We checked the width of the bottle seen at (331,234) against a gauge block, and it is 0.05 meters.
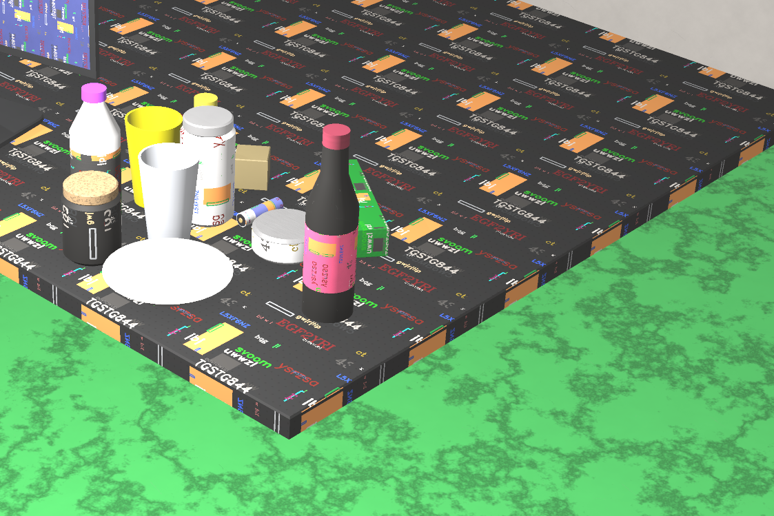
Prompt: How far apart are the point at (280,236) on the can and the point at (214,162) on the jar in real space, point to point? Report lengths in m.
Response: about 0.11 meters

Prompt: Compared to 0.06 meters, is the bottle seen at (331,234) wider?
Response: no

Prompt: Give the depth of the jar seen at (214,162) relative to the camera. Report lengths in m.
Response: about 1.86 meters

